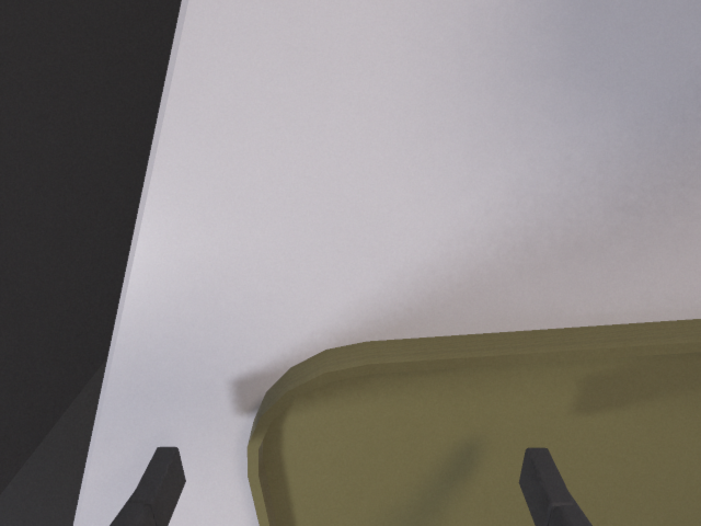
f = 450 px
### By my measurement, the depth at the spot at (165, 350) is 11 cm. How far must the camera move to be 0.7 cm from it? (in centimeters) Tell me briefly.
Going by the figure you gave, it's 10.3 cm.

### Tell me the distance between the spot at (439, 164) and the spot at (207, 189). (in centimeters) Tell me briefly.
Straight line: 4.9 cm.

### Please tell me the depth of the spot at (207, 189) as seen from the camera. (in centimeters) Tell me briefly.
9.3 cm.

